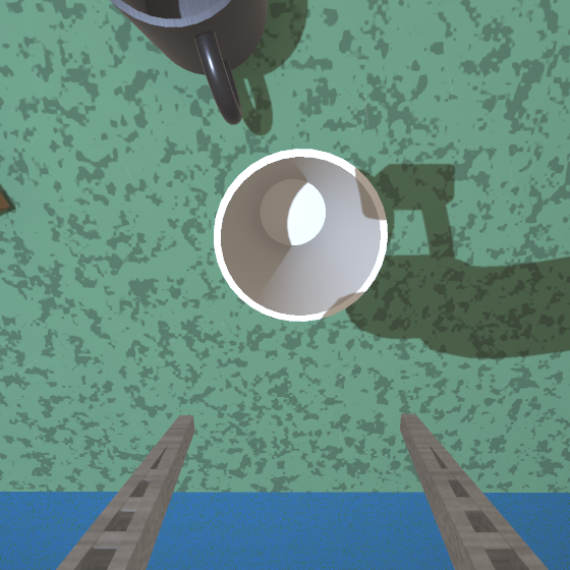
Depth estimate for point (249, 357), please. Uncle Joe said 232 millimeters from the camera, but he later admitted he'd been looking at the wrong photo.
Roughly 294 millimeters from the viewpoint.
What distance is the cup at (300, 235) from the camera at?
Around 259 millimeters.
